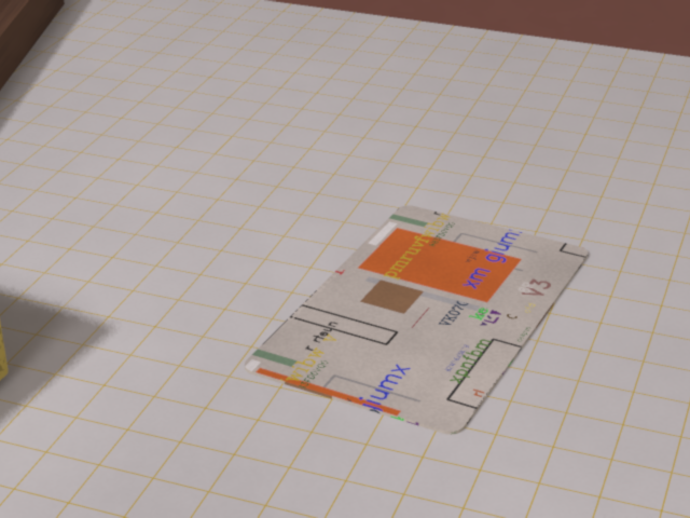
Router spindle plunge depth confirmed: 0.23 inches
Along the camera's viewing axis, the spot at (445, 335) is 13 inches out.
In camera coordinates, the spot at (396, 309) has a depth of 13 inches.
